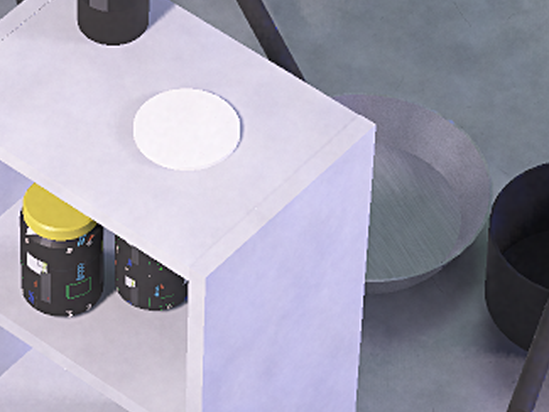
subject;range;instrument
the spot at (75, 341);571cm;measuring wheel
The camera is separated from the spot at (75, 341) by 571cm.
